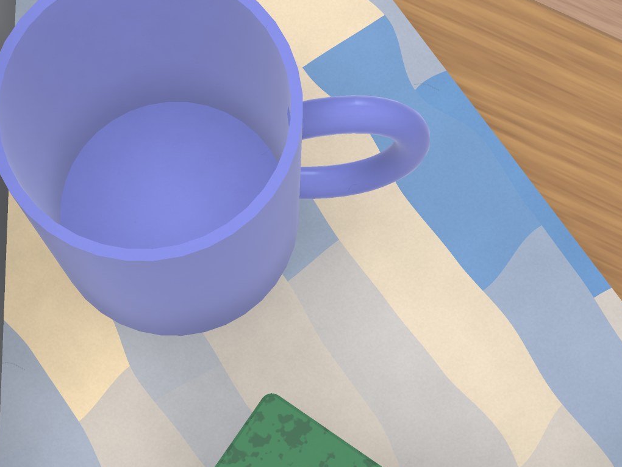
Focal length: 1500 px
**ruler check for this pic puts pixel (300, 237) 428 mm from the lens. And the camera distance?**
428 mm.

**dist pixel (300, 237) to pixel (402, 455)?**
68 mm.

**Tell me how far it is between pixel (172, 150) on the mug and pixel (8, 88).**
94 mm.

